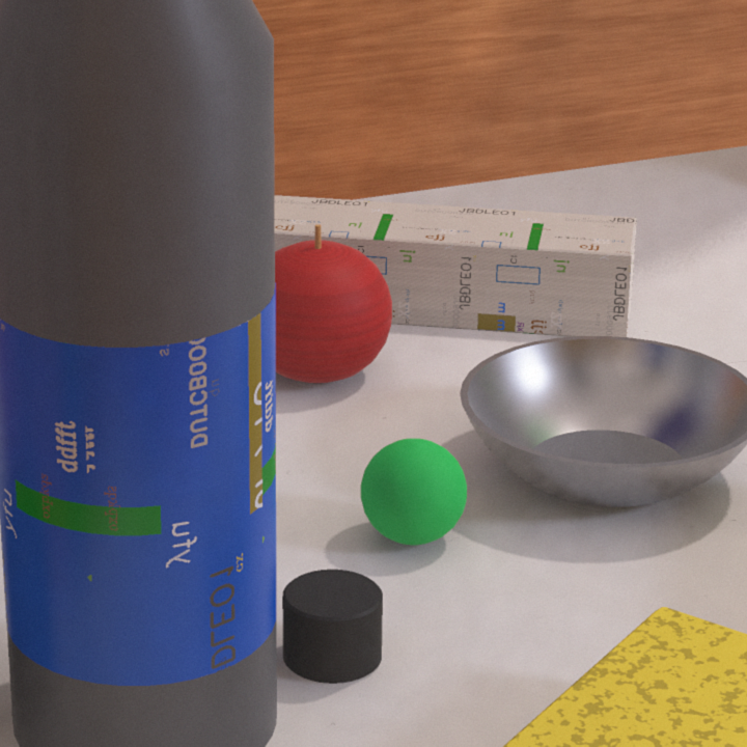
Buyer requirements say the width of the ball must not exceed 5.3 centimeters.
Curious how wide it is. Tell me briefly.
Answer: I'd say 3.9 centimeters.
